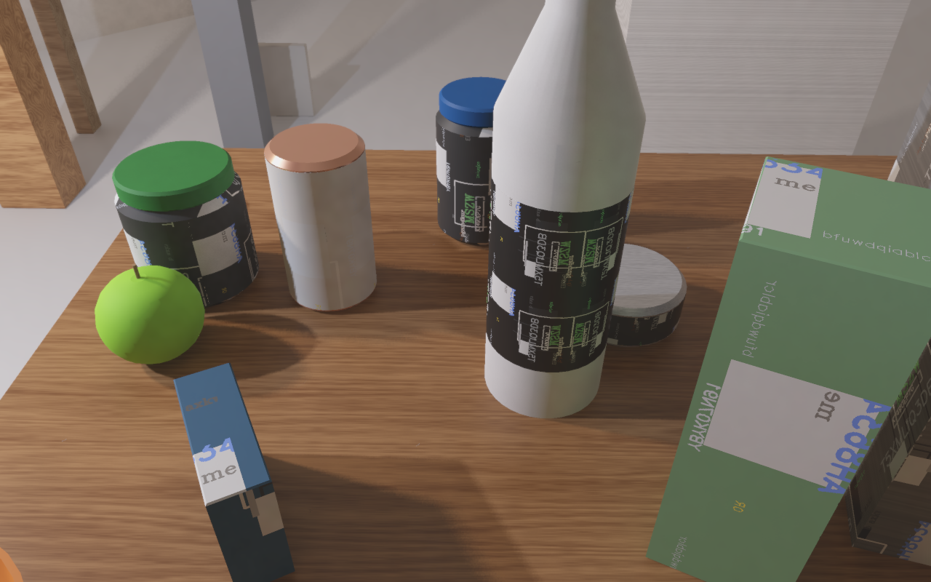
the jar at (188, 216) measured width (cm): 8.3
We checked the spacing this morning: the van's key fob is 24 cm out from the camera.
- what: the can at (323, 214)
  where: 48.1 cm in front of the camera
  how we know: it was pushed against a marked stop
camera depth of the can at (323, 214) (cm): 48.1
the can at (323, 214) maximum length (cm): 13.6
